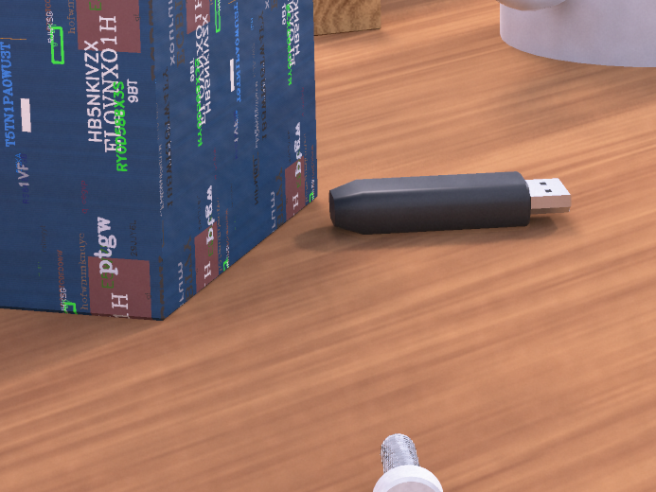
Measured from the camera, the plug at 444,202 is 26 in away.
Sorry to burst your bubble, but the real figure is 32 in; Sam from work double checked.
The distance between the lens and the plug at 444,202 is 32 in.
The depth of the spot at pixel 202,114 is 30 in.
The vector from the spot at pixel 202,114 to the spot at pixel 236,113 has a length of 1 in.
